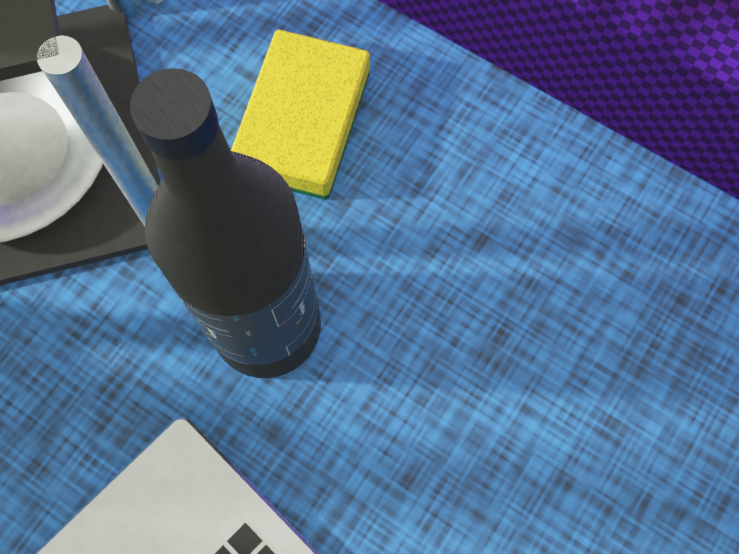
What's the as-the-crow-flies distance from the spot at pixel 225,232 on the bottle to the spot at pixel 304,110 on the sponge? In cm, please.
25.9 centimetres
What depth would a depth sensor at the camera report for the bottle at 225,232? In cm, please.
39.7 centimetres
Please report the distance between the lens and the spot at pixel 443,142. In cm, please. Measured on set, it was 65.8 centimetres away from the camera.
65.8 centimetres
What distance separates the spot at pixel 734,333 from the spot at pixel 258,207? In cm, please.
37.1 centimetres
